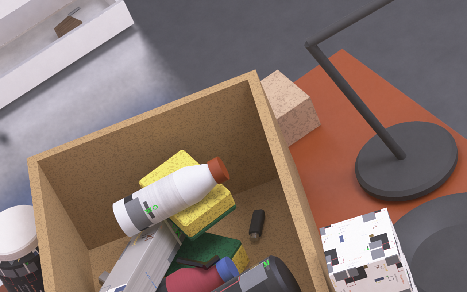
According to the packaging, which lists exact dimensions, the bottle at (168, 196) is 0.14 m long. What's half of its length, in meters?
0.07

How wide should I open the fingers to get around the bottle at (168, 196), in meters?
0.04

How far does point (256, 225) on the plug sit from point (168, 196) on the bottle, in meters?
0.16

